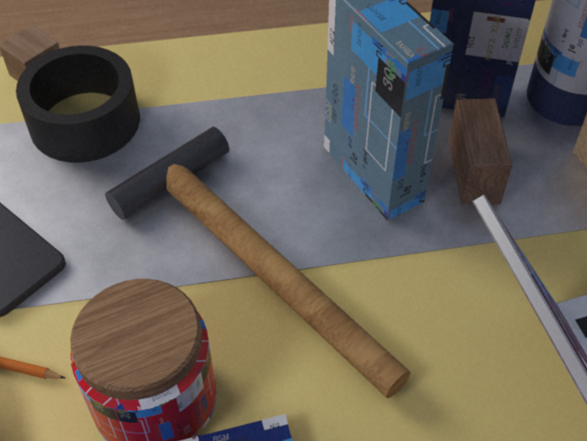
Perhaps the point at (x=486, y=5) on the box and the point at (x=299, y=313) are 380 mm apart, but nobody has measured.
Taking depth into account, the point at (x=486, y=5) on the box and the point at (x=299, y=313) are 292 mm apart.
